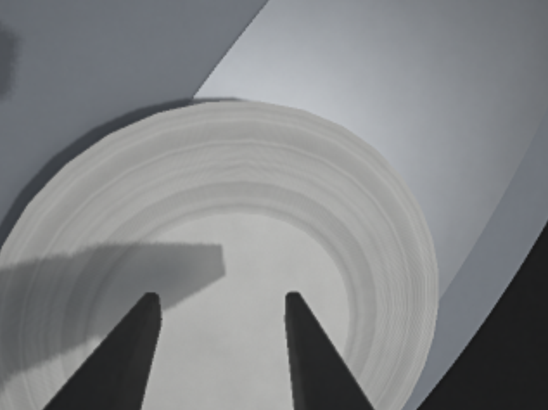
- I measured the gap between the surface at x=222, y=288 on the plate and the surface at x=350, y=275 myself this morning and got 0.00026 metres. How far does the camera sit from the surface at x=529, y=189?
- 0.318 metres
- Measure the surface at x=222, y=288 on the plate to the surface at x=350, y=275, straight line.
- It looks closer to 0.077 metres, so I'd double-check that 0.00026 metres.
